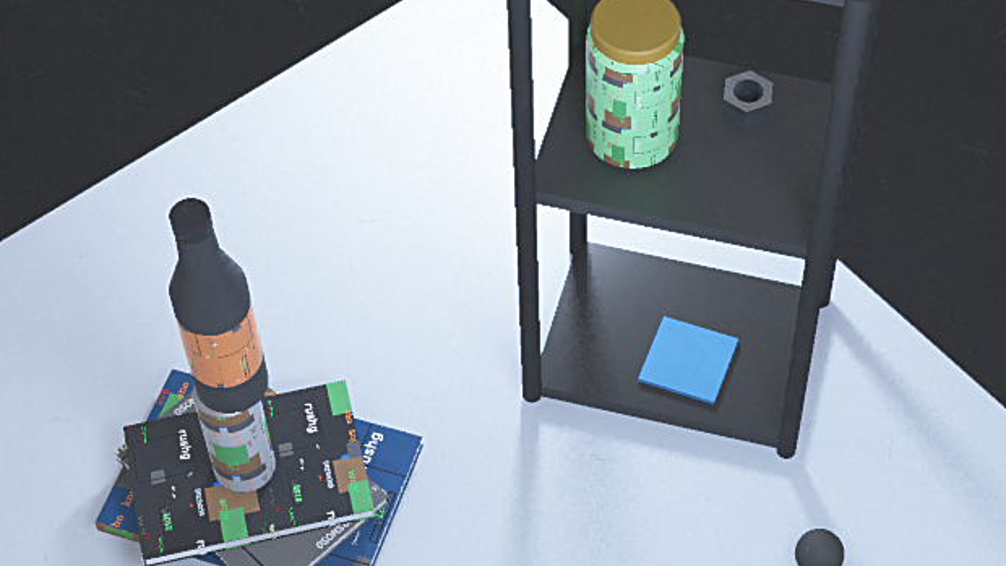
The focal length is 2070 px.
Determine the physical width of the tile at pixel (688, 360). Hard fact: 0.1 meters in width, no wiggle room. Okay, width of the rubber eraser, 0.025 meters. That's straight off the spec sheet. 0.1 meters
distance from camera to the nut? 2.34 meters
